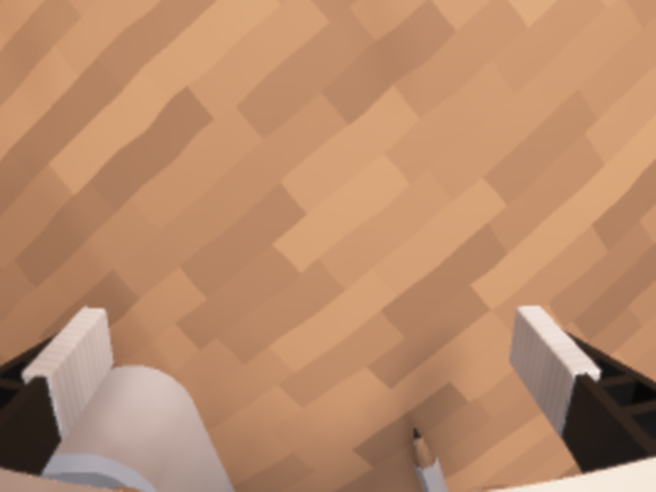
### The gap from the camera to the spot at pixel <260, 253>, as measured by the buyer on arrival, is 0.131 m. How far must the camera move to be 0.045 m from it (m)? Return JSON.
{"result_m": 0.086}

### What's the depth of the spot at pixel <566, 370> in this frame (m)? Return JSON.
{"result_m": 0.078}

